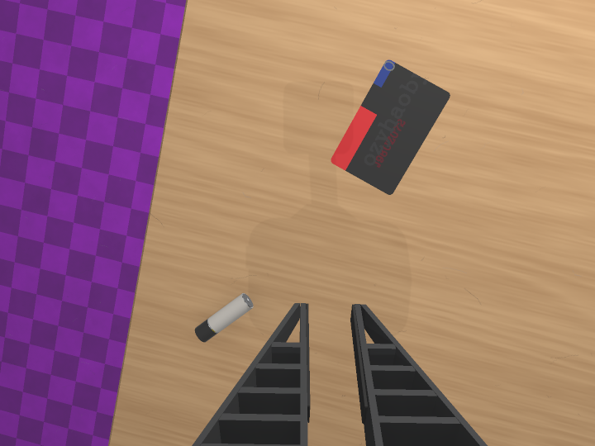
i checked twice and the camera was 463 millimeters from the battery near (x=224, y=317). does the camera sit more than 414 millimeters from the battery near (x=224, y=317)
yes
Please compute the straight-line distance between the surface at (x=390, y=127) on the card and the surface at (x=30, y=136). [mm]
about 1096 millimeters
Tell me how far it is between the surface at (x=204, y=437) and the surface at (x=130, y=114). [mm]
about 1185 millimeters
